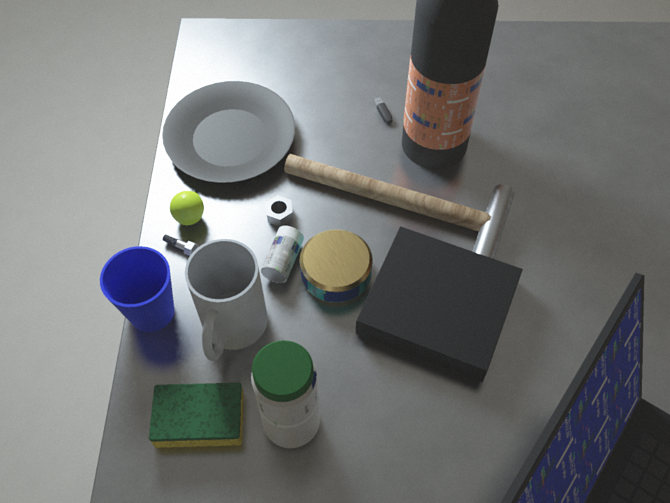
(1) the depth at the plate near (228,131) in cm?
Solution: 100.6
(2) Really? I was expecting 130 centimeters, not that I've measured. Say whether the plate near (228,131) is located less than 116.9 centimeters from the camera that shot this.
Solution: yes
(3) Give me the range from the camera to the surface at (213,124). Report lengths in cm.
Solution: 101.3
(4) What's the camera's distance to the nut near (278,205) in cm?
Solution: 93.6
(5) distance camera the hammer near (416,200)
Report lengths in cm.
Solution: 91.9
